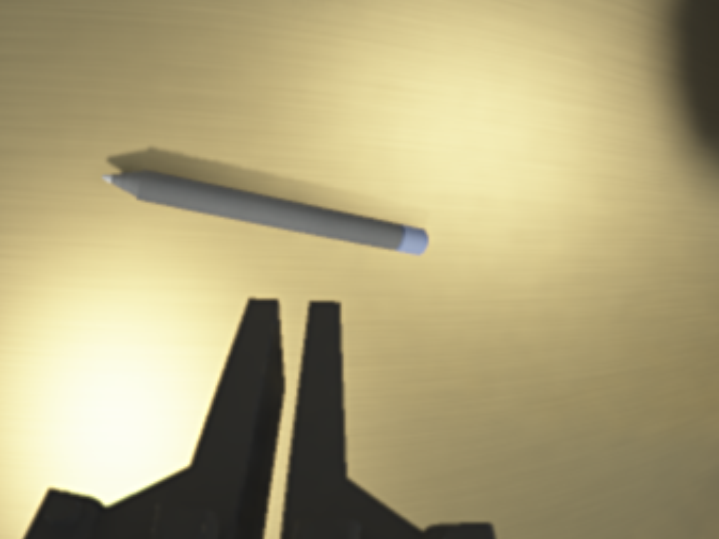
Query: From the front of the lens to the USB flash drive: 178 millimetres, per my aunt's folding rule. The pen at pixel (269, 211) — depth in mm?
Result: The camera sees the pen at pixel (269, 211) at a depth of 162 millimetres.
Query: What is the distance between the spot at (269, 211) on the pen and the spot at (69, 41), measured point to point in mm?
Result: The direct distance between the spot at (269, 211) on the pen and the spot at (69, 41) works out to 78 millimetres.
